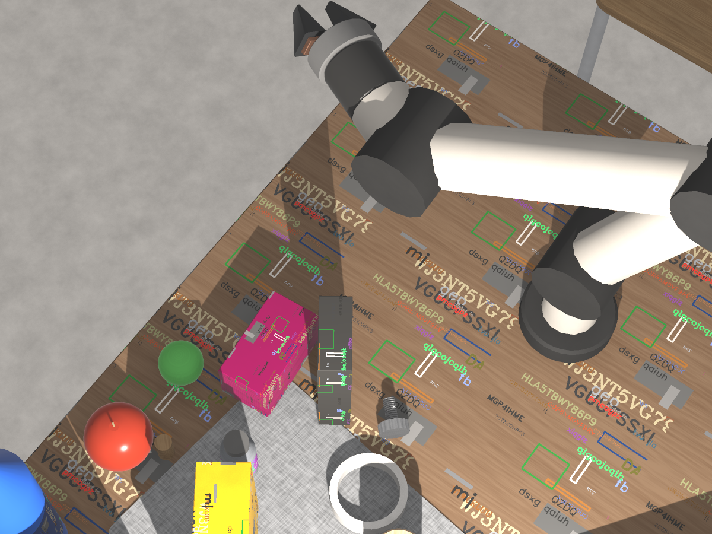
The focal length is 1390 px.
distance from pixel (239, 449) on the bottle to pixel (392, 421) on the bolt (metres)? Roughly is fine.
0.2
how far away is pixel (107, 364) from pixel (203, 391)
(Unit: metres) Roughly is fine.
1.1
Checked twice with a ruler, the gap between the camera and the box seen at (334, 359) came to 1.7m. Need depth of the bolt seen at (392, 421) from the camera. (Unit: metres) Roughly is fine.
1.8
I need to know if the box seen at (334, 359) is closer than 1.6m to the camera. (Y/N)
N
